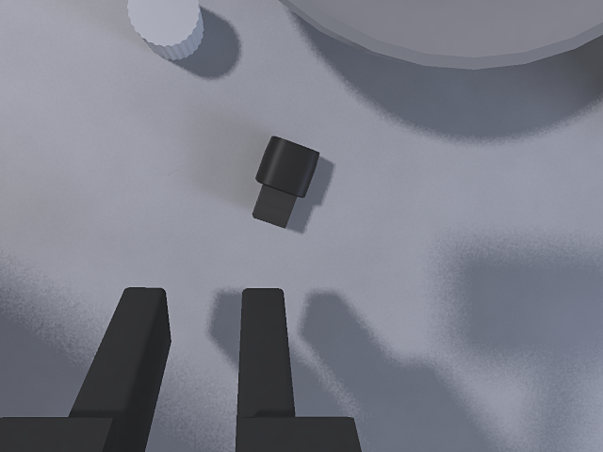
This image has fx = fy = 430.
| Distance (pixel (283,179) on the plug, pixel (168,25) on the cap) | 63 millimetres. |
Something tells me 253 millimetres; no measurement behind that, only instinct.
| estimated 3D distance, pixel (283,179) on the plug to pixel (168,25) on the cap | 63 millimetres. |
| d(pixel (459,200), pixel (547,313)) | 69 millimetres. |
